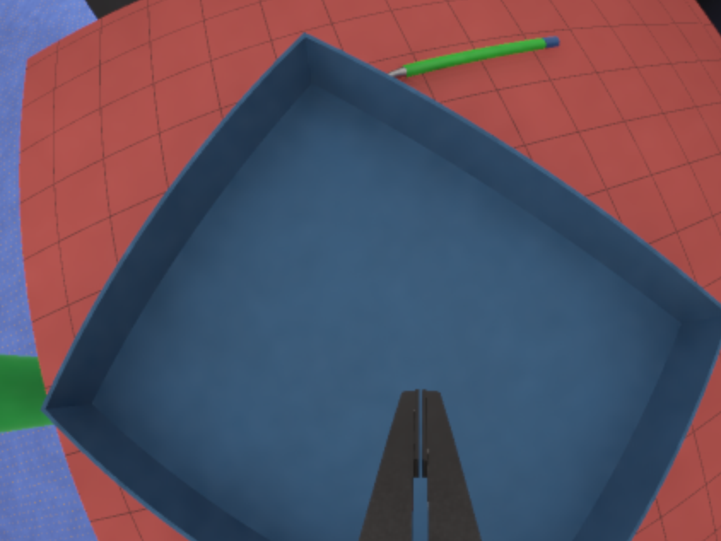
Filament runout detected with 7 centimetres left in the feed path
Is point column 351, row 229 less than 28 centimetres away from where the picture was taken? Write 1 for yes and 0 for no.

1

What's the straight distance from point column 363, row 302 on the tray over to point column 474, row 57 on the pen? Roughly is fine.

Approximately 16 centimetres.

